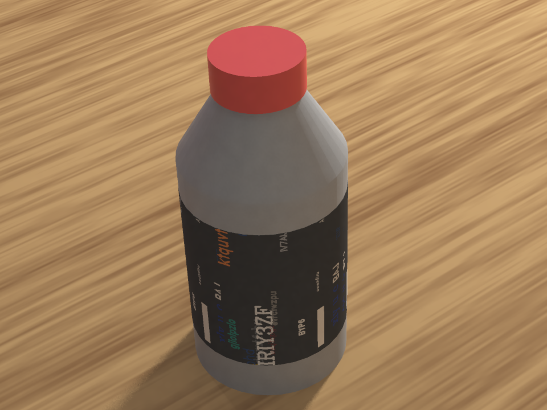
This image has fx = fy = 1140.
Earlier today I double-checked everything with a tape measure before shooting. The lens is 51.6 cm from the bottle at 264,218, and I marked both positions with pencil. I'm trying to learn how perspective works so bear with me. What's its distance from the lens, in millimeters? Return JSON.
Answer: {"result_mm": 516}
